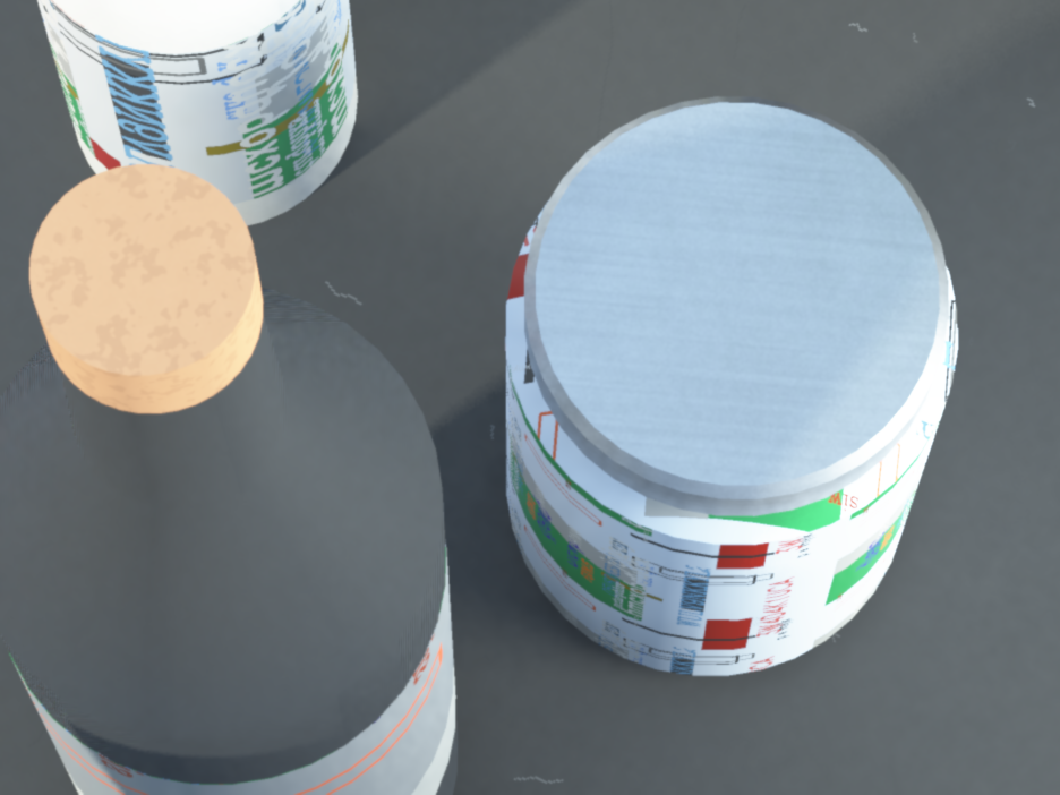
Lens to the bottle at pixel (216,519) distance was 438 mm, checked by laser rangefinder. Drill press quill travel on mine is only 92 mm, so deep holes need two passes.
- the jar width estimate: 60 mm
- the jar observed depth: 529 mm
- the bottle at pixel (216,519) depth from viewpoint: 438 mm
